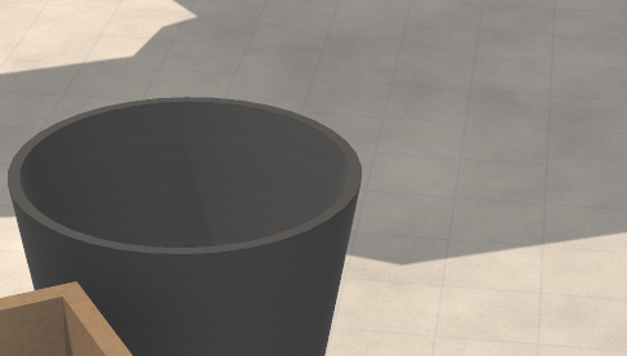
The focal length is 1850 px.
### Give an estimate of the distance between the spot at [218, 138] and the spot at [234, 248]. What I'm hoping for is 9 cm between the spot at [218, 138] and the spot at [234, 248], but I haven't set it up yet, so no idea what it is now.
8.1 cm.

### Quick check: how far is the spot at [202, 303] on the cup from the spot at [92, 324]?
3.1 cm.

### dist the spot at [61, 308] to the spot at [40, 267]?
2.7 cm.

